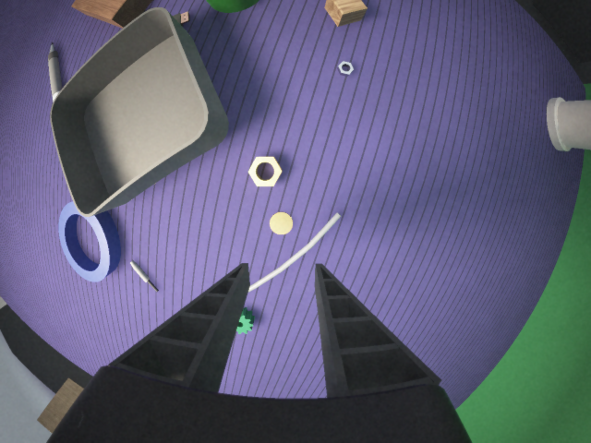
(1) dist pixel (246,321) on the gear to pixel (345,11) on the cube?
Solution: Roughly 32.9 centimeters in a straight line.
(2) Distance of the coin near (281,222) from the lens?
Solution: About 22.8 centimeters from the camera.
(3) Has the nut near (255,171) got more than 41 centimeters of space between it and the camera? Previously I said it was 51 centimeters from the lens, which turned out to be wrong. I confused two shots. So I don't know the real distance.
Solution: Nope
